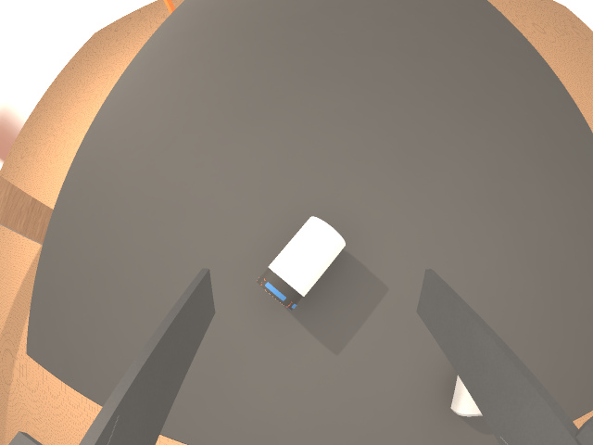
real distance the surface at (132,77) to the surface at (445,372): 61.8 cm
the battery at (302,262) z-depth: 17.3 cm
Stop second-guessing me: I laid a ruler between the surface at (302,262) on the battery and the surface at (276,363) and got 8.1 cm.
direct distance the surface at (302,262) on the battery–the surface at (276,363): 8.1 cm
